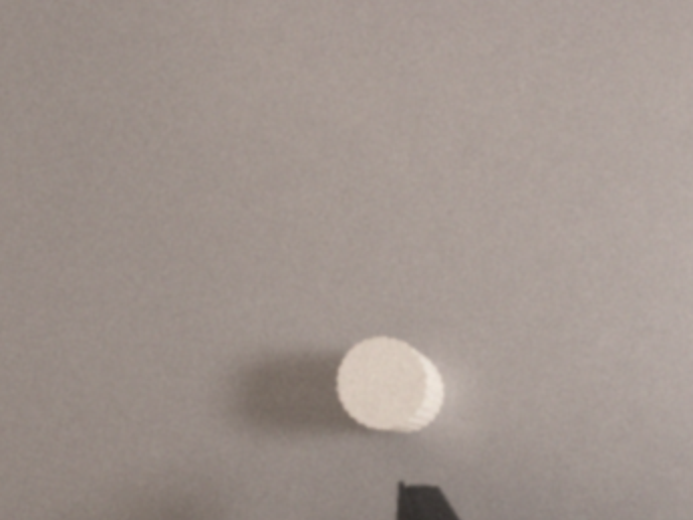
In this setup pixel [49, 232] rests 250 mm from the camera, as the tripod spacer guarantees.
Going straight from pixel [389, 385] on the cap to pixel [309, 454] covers 40 mm.
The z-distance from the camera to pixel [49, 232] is 250 mm.
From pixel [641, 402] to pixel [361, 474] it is 67 mm.
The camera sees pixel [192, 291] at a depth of 235 mm.
